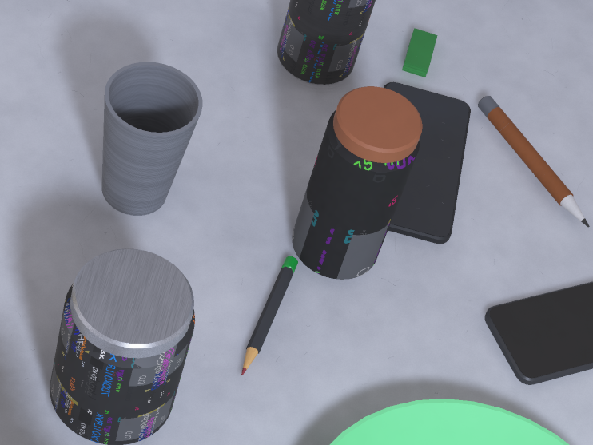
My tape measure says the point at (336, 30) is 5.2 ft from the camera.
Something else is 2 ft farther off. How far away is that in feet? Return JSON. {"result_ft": 7.2}
